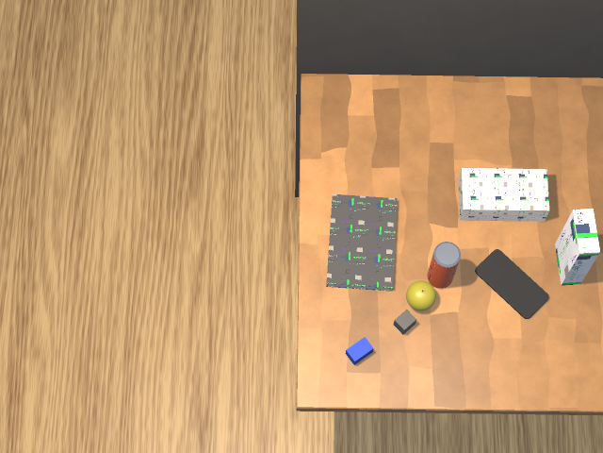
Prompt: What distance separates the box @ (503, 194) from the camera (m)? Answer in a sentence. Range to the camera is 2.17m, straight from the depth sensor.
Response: The depth is 2.17m.

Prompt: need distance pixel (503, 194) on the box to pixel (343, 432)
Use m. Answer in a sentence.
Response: I get 0.7m.

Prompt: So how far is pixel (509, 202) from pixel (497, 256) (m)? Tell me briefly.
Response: Straight line: 0.09m.

